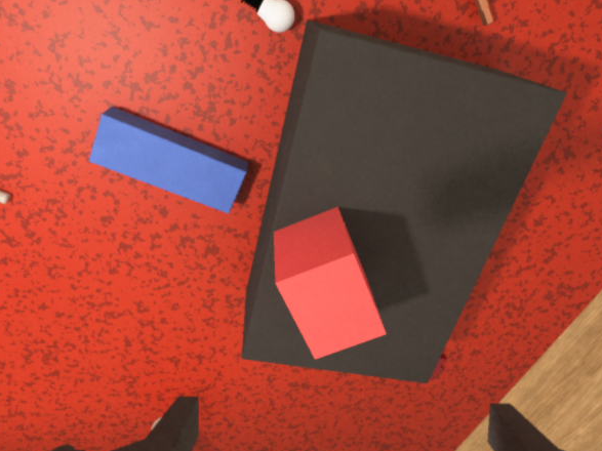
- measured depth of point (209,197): 13 inches
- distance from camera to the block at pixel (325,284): 9.1 inches
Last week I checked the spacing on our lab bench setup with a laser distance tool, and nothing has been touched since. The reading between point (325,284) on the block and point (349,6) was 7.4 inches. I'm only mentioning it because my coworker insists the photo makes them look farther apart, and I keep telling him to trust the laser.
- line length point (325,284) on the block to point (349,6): 7.4 inches
